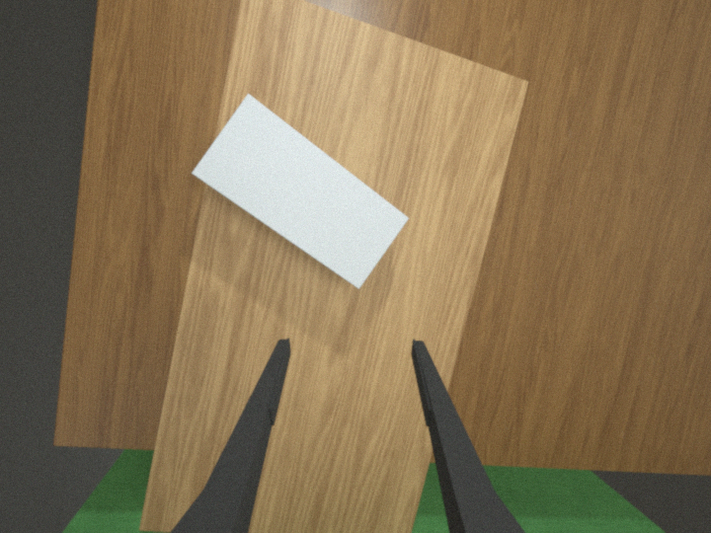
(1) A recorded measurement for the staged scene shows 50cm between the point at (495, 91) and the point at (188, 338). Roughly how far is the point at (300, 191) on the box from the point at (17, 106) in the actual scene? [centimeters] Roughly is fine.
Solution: 133
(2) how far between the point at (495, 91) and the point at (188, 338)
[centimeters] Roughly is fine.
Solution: 50
